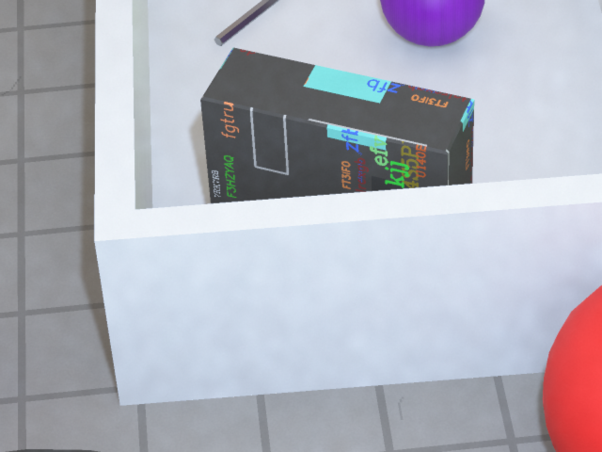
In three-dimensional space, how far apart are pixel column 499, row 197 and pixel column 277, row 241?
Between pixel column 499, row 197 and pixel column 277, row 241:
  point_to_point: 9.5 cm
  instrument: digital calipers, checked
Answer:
9.5 cm
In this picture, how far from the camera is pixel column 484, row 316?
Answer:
90.5 cm
